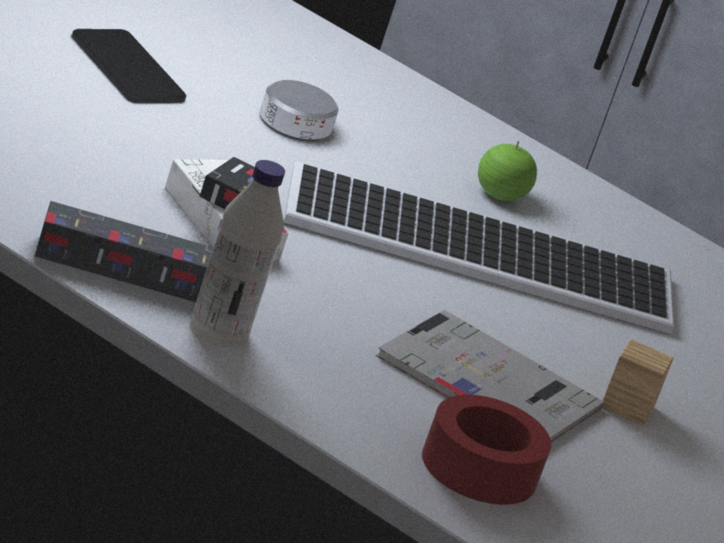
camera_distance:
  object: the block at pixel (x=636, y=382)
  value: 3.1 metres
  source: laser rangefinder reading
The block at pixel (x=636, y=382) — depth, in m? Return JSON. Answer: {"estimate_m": 3.1}
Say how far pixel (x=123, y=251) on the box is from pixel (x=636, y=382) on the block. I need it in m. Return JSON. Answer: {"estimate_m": 0.5}
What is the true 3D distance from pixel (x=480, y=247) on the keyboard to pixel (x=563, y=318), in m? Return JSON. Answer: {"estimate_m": 0.12}
